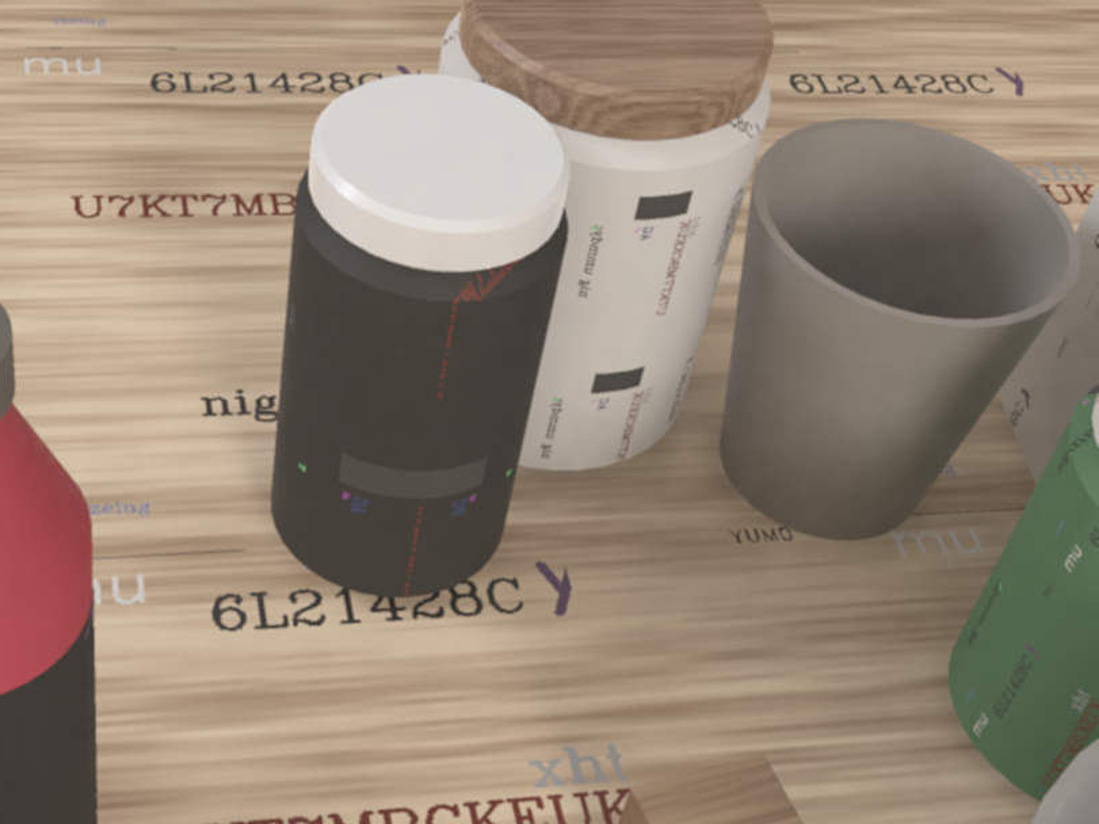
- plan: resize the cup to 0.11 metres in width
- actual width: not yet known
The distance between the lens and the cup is 0.48 metres.
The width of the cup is 0.08 metres.
